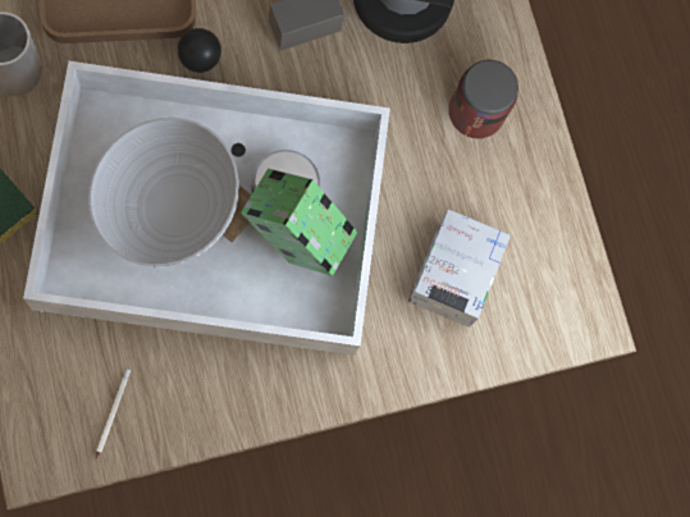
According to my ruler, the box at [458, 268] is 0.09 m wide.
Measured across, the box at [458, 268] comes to 0.09 m.
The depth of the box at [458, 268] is 1.78 m.
